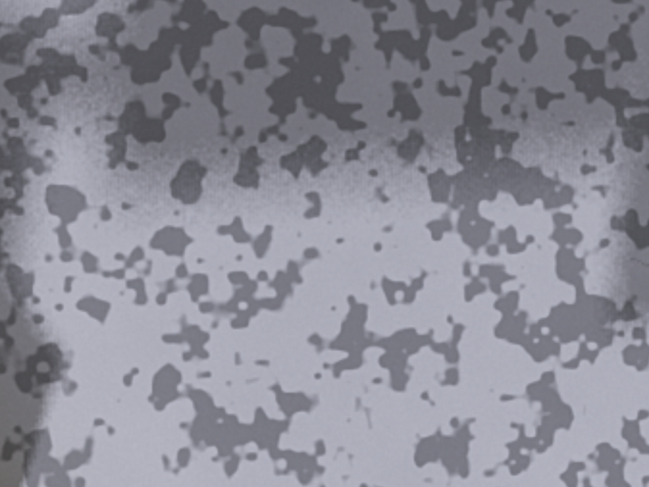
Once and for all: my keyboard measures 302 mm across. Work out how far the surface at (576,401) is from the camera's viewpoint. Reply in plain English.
Looks like 194 mm.
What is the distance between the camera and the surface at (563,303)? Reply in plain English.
Somewhere near 193 mm.
